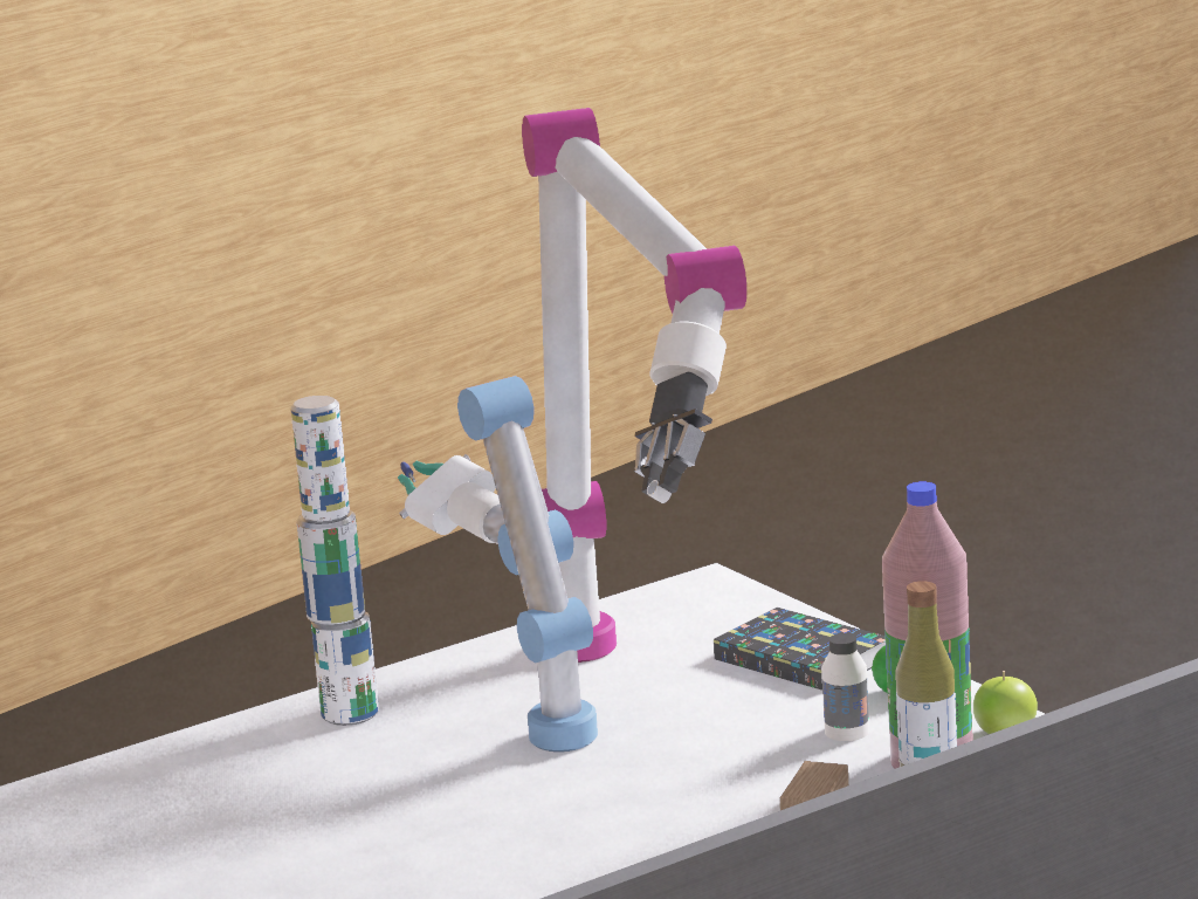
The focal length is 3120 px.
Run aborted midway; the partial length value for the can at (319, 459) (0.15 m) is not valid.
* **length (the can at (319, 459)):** 0.14 m
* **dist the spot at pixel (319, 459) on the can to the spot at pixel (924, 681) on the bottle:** 0.72 m
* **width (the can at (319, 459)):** 0.05 m
